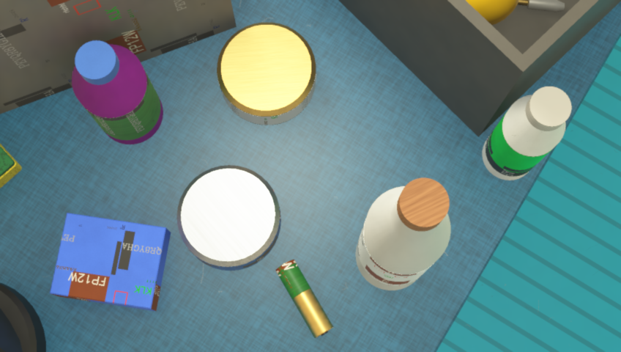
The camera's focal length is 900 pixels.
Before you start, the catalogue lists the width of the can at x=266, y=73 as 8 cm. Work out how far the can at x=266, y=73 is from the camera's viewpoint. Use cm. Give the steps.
Actual span ≈ 8.0 cm (your figure)
Endpoints: (217, 73), (315, 73)
Span in pixels = 315 - 217 = 98 px
Distance from the camera = focal length · actual span / span in pixels = 900 · 8.0 / 98 = 73.5 cm
